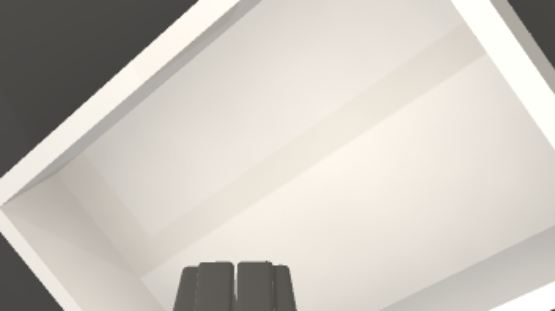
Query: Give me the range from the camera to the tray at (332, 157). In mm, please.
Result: ~158 mm.
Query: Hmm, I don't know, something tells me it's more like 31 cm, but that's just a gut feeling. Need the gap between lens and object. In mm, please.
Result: ~158 mm.
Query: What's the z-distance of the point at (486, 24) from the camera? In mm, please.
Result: ~115 mm.
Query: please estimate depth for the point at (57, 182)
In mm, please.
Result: ~184 mm.
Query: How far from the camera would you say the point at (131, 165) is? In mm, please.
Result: ~177 mm.
